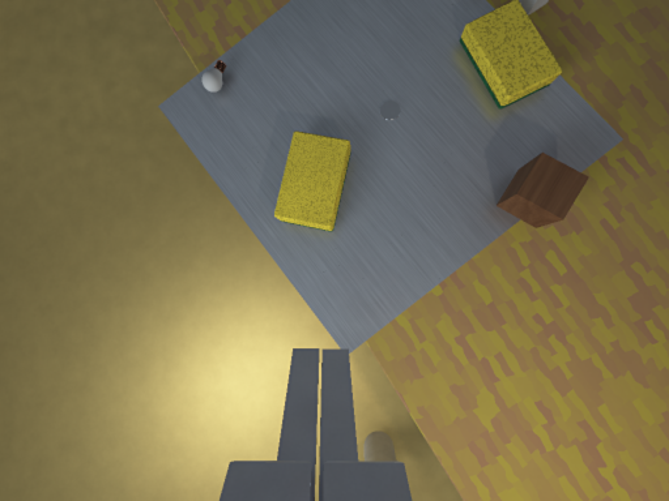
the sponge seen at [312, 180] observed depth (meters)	0.359
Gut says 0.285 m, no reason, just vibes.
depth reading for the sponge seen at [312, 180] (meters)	0.359
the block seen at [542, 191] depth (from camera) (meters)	0.317
